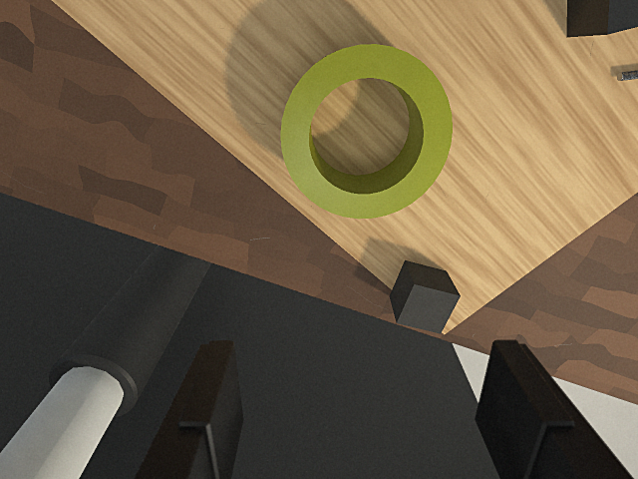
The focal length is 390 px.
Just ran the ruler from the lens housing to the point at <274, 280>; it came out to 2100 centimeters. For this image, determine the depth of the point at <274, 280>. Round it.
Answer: Roughly 36 centimeters. The 2100 centimeters figure must have the wrong number or unit.
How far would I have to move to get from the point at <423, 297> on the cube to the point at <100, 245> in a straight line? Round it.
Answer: It's about 80 centimeters.
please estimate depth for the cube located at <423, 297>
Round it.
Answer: About 32 centimeters from the camera.
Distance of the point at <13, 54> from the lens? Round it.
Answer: Roughly 28 centimeters from the viewpoint.
